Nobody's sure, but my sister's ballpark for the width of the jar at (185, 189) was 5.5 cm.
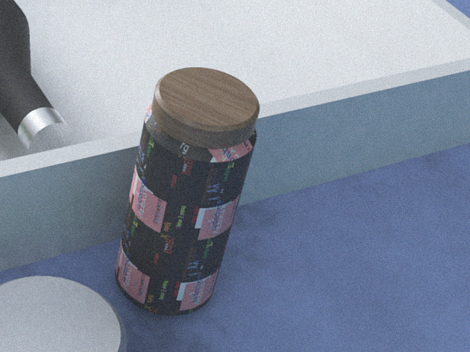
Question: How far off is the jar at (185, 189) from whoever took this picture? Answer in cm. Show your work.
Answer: Real size ≈ 5.9 cm
Edges: (132, 180), (238, 202)
Size in pixels = √((238 - 132)² + (202 - 180)²) = 108 px
Focal length ≈ 1040 px
Depth = focal length × real size / size in pixels = 1040 × 5.9 / 108 = 56.8 cm
